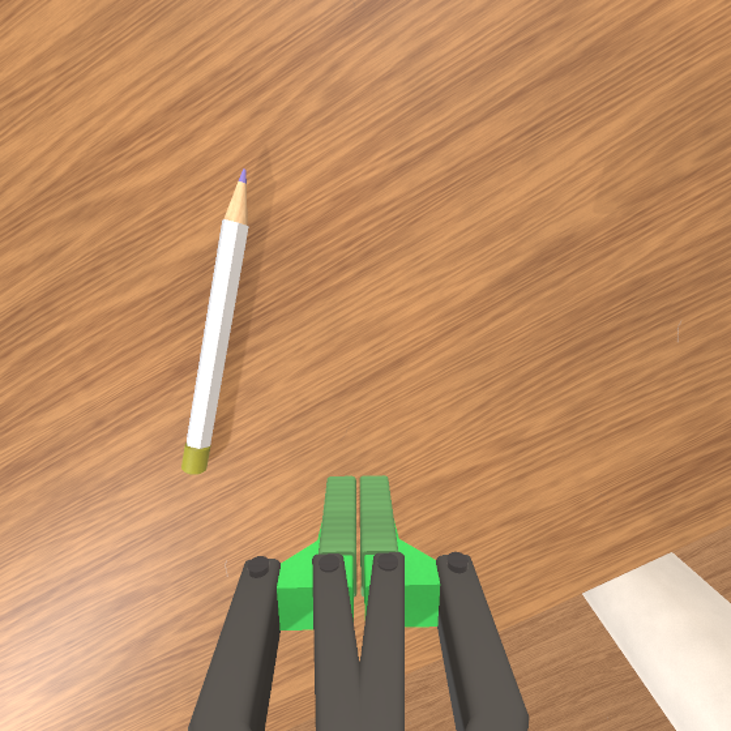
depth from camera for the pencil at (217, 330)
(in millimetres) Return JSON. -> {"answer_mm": 162}
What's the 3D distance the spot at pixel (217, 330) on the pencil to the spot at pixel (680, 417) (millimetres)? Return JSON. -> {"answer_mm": 203}
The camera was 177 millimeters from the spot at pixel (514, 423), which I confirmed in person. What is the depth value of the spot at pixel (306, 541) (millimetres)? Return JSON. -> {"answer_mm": 190}
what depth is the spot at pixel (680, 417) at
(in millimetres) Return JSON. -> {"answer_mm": 175}
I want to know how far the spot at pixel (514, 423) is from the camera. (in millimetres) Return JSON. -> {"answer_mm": 177}
